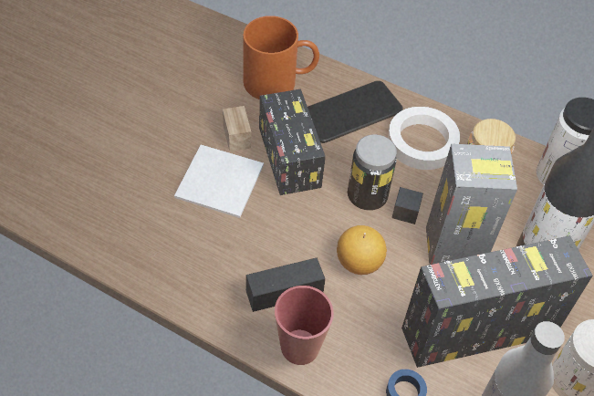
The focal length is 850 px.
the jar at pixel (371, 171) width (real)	2.3 in
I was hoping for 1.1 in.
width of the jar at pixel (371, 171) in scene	2.3 in
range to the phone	54.3 in
